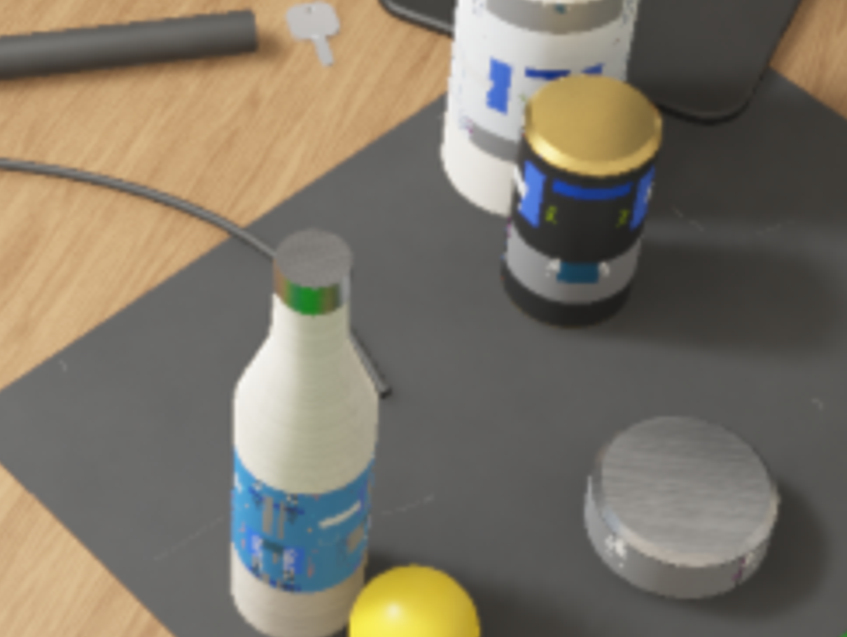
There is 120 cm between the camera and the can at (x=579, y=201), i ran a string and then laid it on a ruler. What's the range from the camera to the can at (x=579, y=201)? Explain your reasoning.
Depth = 120.0 cm, as given
Answer: 120.0 cm
